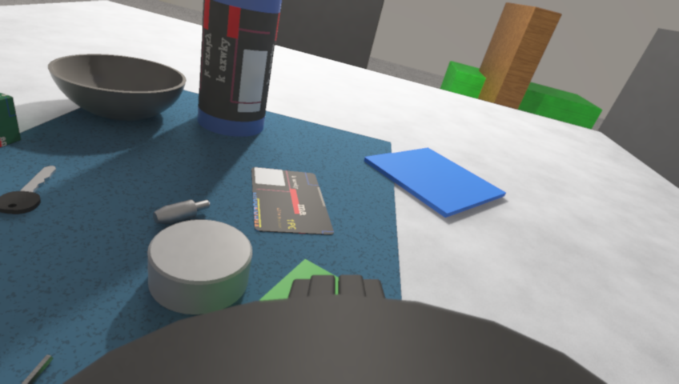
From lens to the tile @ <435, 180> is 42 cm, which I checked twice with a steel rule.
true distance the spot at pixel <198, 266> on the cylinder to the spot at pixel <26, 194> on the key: 14 cm.
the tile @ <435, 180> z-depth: 42 cm.
